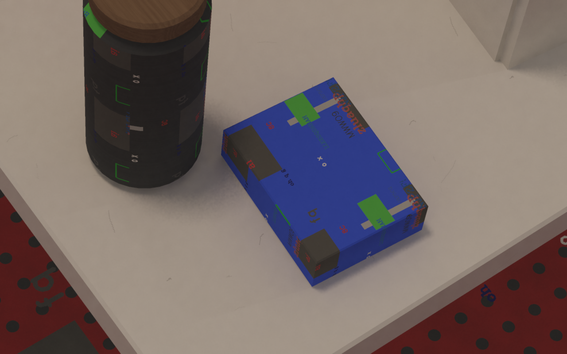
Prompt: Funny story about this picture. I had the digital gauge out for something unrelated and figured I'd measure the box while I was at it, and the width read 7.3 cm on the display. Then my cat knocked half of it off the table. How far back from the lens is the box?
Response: Roughly 100.3 cm.

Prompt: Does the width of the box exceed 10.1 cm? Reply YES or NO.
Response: NO.

